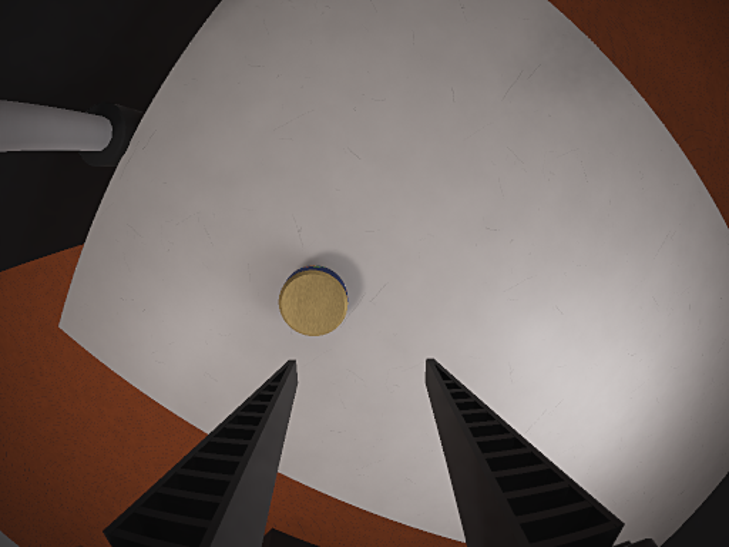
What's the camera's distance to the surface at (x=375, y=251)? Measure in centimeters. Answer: ~47.6 cm
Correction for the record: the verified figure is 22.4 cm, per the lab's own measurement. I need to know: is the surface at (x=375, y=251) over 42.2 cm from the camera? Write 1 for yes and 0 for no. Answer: 0
